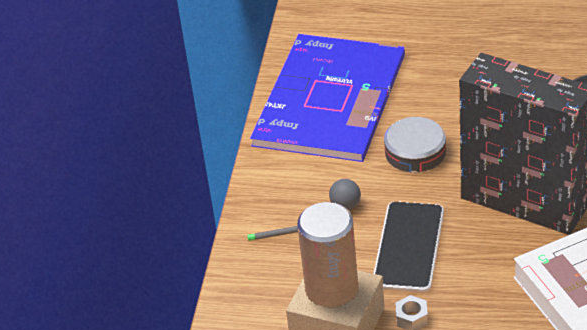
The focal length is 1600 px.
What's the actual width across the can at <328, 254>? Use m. Probably around 0.07 metres.
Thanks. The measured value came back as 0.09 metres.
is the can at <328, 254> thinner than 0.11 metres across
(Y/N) Y
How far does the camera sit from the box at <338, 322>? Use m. That's 2.66 metres.
